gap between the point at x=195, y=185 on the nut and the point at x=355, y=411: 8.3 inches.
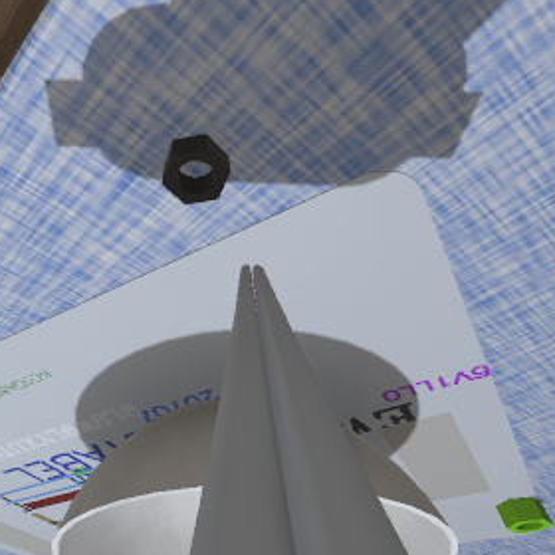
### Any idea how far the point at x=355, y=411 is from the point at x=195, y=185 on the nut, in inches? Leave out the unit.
8.3

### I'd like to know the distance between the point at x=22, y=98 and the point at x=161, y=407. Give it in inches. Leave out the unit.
8.6

